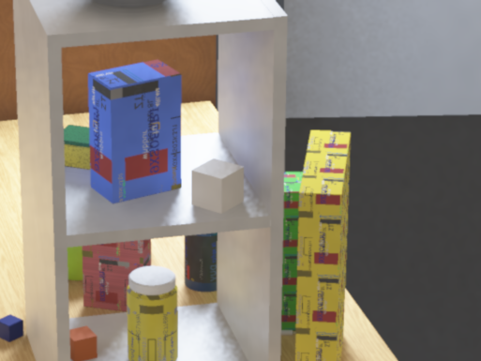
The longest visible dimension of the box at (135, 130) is 0.17 m.
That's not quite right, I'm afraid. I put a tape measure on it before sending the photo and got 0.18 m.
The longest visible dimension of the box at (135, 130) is 0.18 m.
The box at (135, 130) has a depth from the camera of 2.8 m.
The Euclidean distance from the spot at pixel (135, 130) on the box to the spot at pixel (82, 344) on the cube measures 0.36 m.
